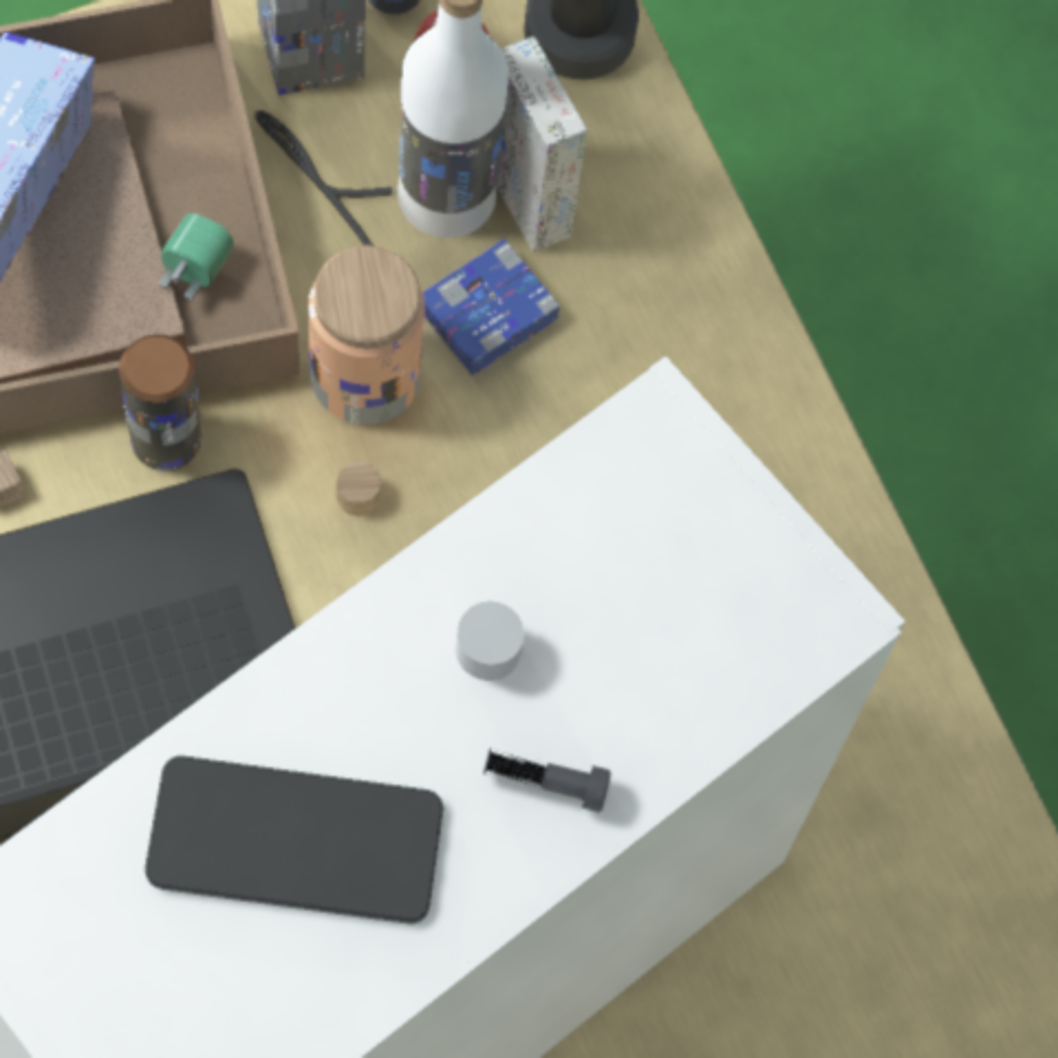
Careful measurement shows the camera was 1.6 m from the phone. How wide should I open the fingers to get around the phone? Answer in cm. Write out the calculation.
Distance = 160.0 cm (from the question)
Edge pixels: (284, 907), (303, 771)
Size in the image = √((303 - 284)² + (907 - 771)²) = 137 px
Focal length ≈ 3030 px
Real size = distance · size in the image / focal length = 160.0 · 137 / 3030 = 7.2 cm
